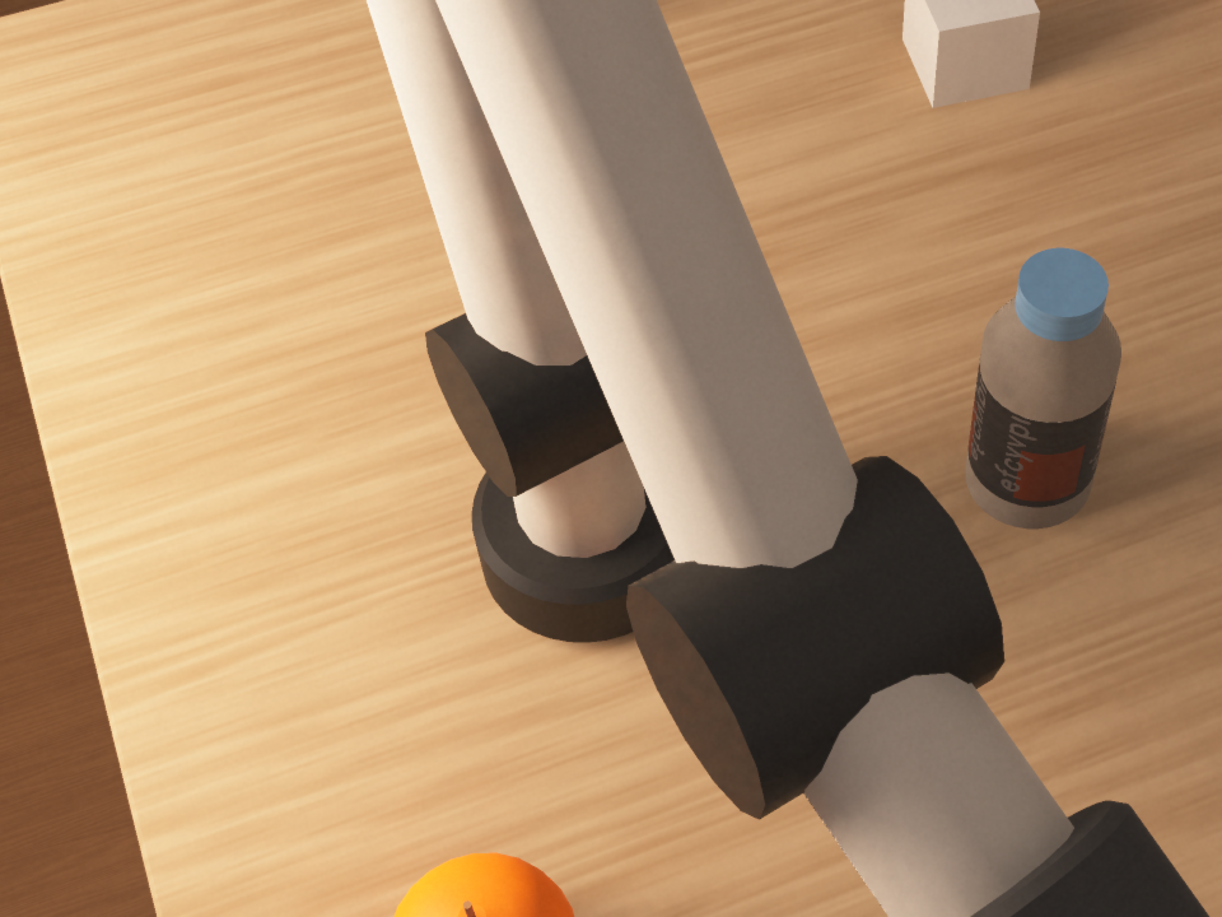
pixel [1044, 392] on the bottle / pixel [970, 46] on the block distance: 22.7 centimetres
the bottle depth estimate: 66.4 centimetres
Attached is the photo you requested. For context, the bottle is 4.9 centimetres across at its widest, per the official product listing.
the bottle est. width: 4.9 centimetres
